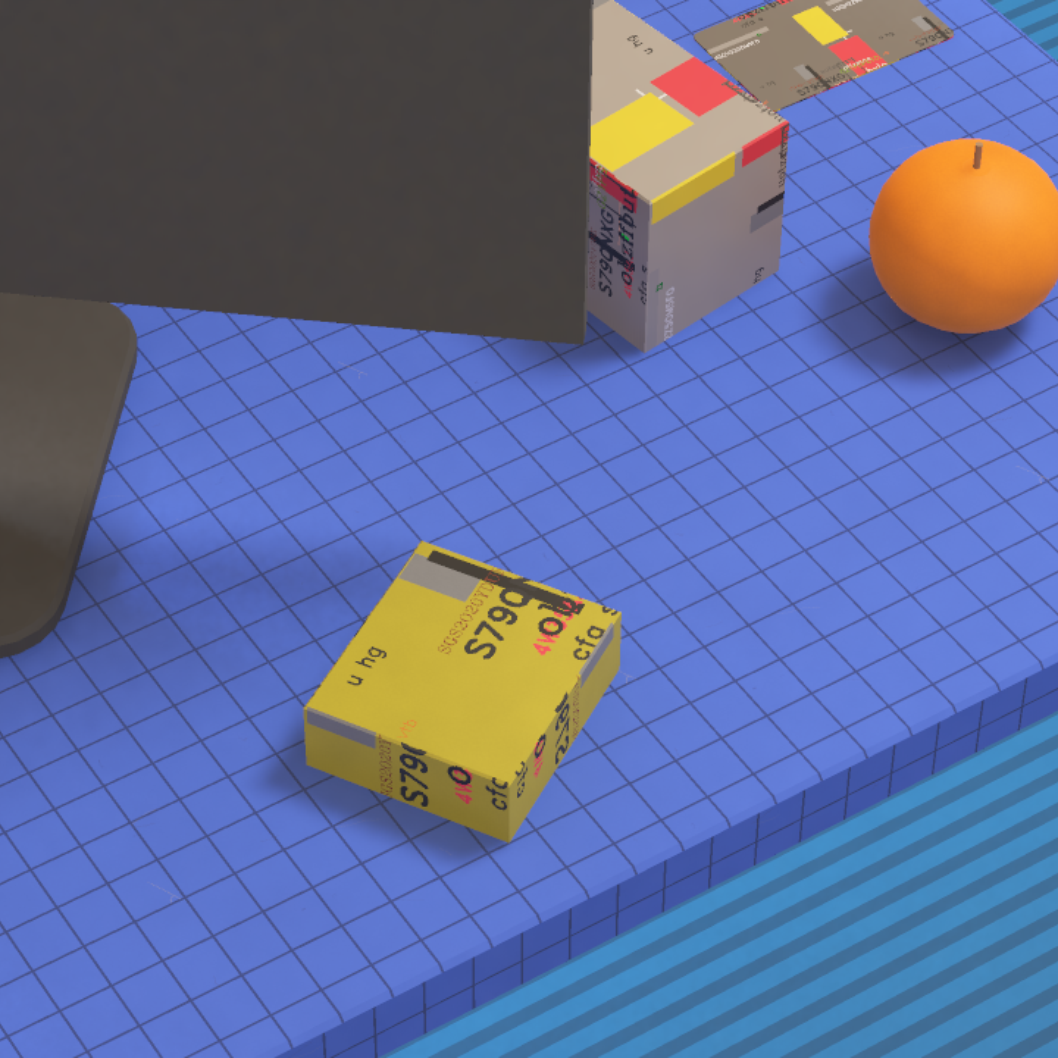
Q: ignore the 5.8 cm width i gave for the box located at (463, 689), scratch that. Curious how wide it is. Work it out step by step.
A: Depth ≈ 118.0 cm
Endpoints: (348, 644), (577, 732)
Span in pixels = √((577 − 348)² + (732 − 644)²) = 245 px
Focal length ≈ 3760 px
Physical span = depth × span in pixels / focal length = 118.0 × 245 / 3760 = 7.7 cm
